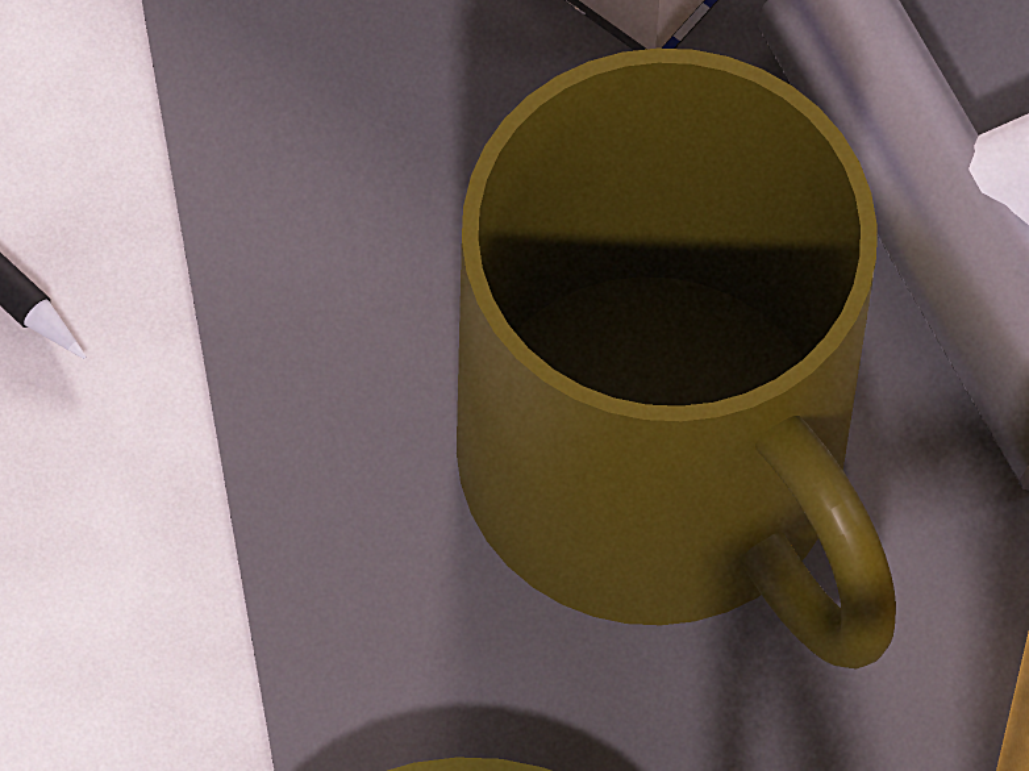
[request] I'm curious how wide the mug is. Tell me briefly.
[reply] 0.08 m
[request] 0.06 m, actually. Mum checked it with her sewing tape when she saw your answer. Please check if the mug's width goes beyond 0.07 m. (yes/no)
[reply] No.
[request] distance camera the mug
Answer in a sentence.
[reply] The depth is 1 m.
